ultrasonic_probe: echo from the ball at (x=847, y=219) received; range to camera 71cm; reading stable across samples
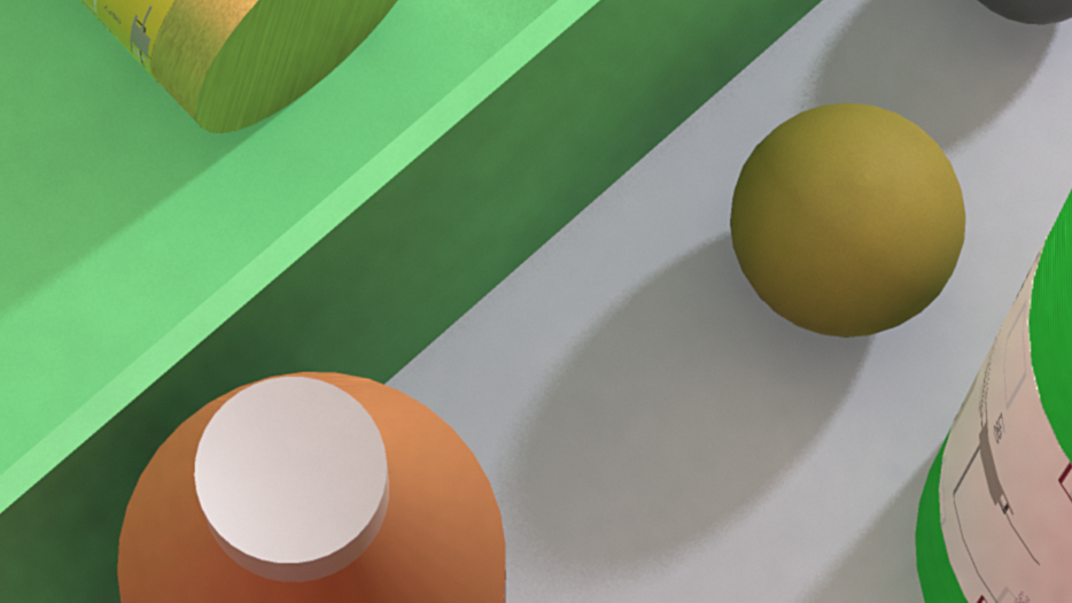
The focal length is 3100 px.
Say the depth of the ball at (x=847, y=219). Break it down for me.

Distance ≈ 71.0 cm (from the question)
So the depth is 71.0 cm.
